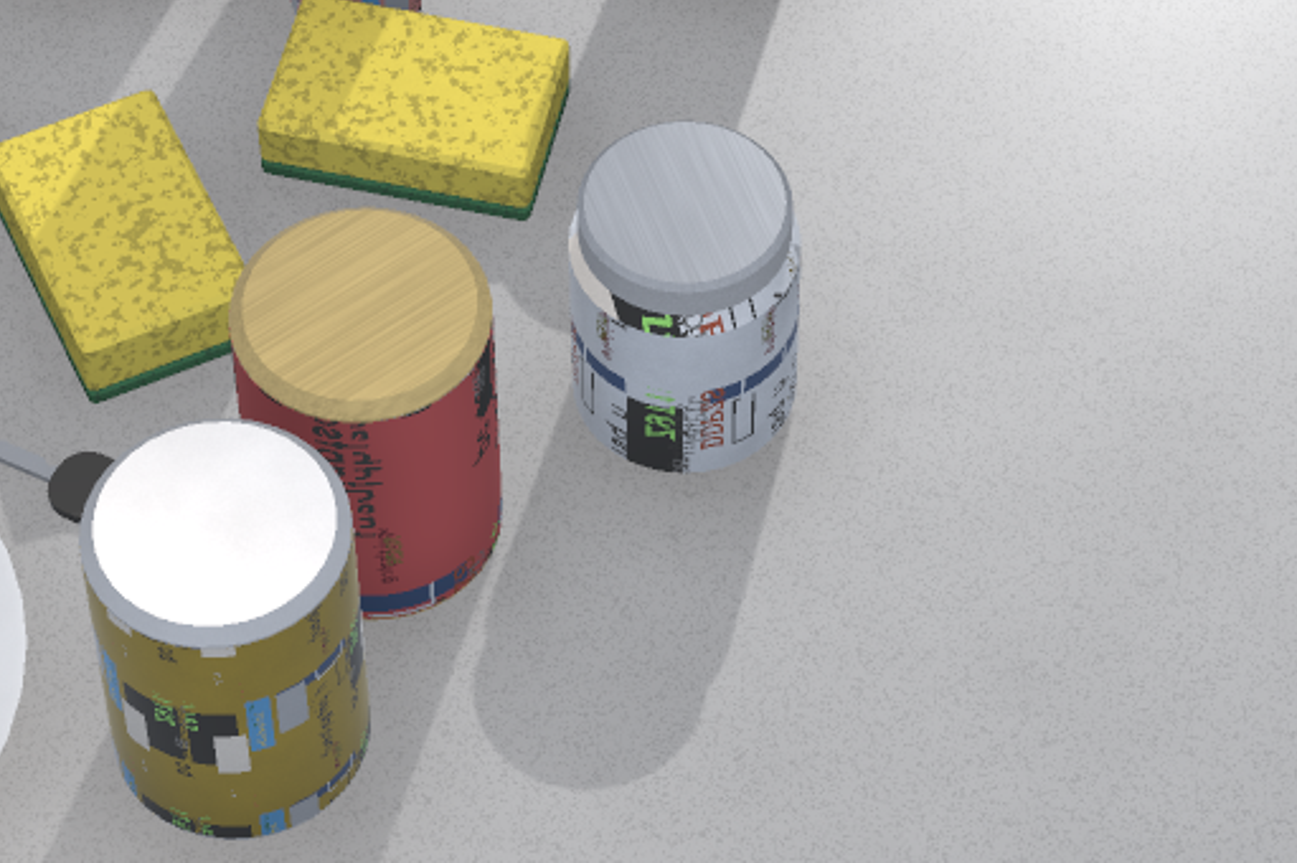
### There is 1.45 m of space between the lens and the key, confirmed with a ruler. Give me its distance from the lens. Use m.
The camera sees the key at a depth of 1.45 m.

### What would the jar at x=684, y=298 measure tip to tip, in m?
The span of the jar at x=684, y=298 along its longest direction is 0.11 m.

